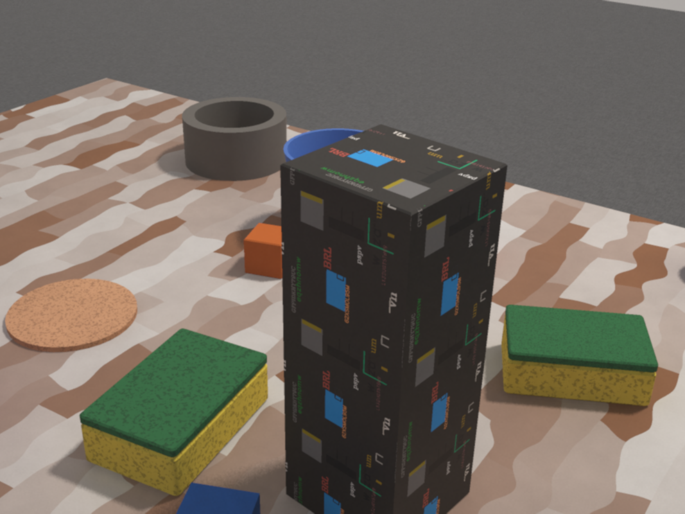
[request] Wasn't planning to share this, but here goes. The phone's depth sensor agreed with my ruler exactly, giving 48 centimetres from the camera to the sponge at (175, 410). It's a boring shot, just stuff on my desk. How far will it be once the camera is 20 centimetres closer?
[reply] 28 centimetres
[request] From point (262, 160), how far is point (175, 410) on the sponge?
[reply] 39 centimetres
